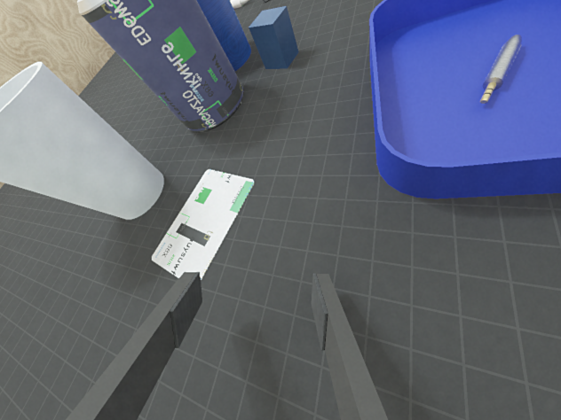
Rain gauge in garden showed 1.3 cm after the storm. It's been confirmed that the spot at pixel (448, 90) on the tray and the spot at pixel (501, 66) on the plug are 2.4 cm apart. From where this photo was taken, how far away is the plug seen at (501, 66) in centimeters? The camera is 12.4 cm from the plug seen at (501, 66).
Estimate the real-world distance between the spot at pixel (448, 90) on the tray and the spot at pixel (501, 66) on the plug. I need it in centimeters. No need to estimate: it's 2.4 cm.
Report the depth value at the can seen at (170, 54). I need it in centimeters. That's 15.8 cm.
